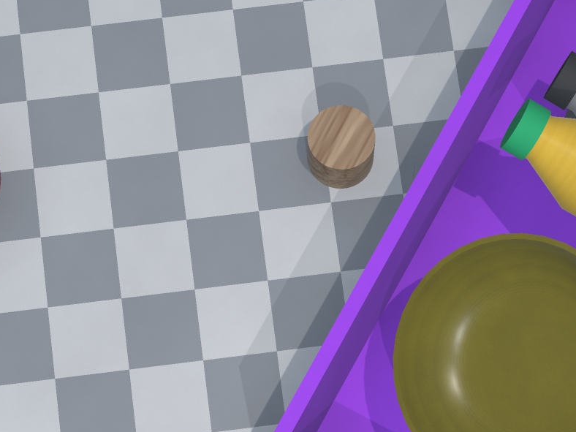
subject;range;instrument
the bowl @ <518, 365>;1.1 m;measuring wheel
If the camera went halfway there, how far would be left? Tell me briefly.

That comes to 0.55 m.

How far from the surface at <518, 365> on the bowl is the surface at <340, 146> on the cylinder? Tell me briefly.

0.15 m

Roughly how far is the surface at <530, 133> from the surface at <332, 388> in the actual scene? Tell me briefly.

It comes to 0.16 m.

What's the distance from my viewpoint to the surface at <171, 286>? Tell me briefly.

That's 1.19 m.

